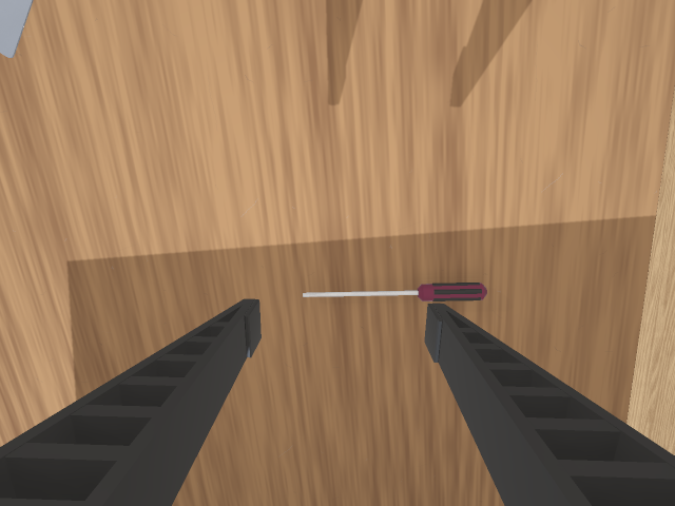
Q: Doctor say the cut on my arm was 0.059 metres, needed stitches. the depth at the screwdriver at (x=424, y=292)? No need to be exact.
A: The depth of the screwdriver at (x=424, y=292) is 0.22 metres.
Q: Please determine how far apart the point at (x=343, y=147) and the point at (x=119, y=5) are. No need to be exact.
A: In the real scene, the point at (x=343, y=147) and the point at (x=119, y=5) are separated by 0.16 metres, point to point.
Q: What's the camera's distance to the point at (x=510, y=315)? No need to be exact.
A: Along the camera's viewing axis, the point at (x=510, y=315) is 0.24 metres out.
